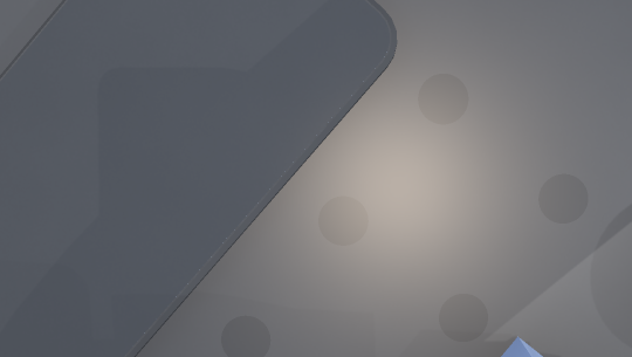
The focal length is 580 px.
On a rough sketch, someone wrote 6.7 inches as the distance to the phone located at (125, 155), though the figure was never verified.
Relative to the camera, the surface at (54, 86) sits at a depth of 6.4 inches.
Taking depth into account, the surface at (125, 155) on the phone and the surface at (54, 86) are 1 inch apart.
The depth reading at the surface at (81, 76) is 6.4 inches.
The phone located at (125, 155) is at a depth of 6.4 inches.
